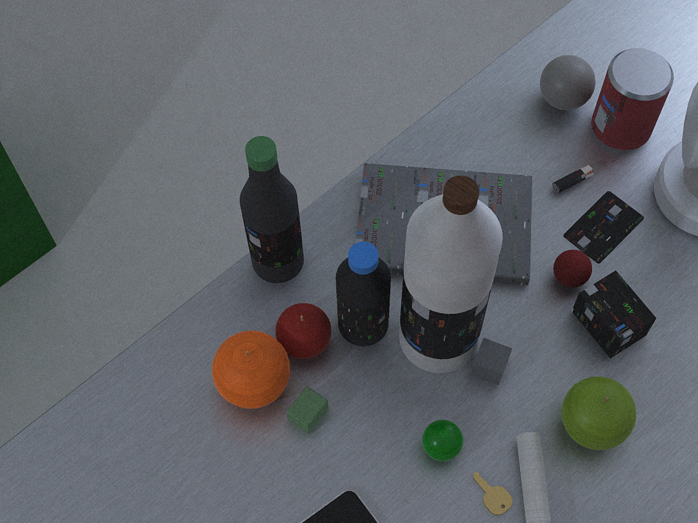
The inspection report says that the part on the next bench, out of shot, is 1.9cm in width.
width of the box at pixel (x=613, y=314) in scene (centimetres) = 6.5
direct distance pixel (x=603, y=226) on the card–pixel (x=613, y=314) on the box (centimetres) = 14.2
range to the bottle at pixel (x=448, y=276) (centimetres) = 95.4
